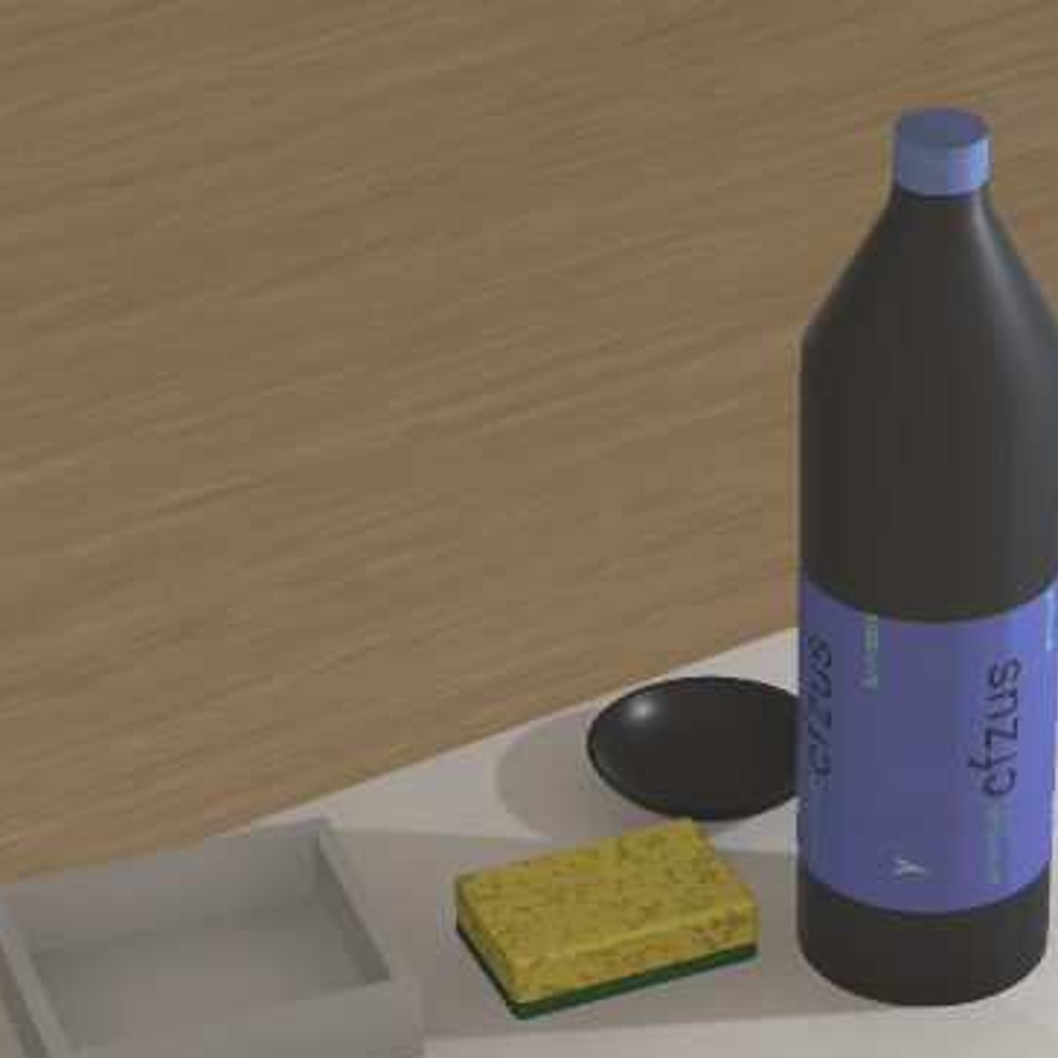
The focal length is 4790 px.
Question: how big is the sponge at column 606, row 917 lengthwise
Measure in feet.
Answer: 0.3 ft

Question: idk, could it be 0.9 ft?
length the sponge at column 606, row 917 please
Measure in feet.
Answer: 0.3 ft

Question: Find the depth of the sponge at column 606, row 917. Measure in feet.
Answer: 5.4 ft

